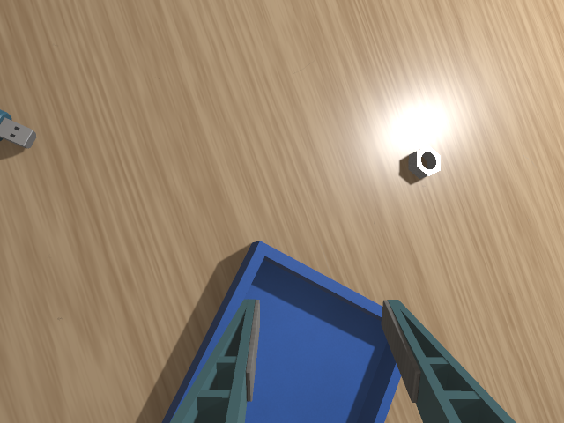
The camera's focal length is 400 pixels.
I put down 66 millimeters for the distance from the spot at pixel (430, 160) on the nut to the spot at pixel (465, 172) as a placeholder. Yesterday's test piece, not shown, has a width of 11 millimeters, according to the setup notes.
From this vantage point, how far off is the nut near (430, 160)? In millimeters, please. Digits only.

238

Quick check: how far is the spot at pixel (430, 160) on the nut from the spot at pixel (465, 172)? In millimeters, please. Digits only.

29

